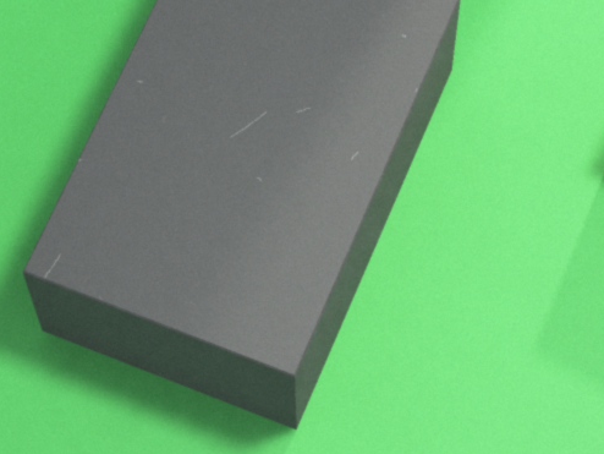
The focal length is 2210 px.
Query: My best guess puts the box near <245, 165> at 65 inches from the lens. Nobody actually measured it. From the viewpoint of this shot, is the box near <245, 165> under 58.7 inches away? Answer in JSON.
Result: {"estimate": true}
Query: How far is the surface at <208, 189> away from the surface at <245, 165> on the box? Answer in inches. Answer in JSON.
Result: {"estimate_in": 0.8}
